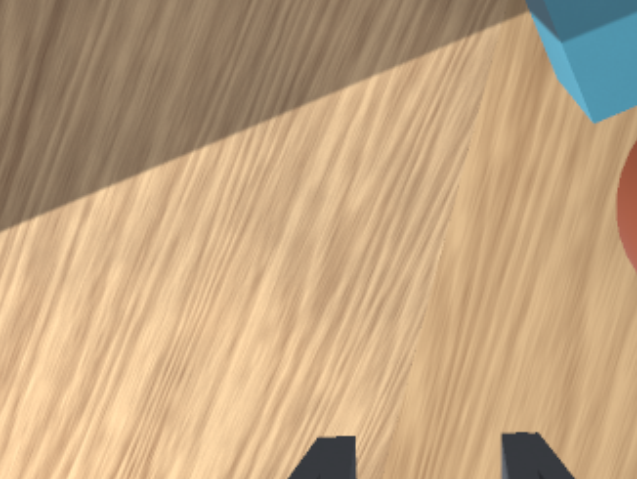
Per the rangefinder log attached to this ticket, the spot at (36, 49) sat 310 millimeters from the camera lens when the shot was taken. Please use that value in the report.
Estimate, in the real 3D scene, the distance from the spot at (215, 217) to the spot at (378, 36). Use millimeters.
approximately 80 mm
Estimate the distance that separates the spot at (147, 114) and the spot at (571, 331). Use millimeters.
approximately 157 mm
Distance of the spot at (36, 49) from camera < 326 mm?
yes
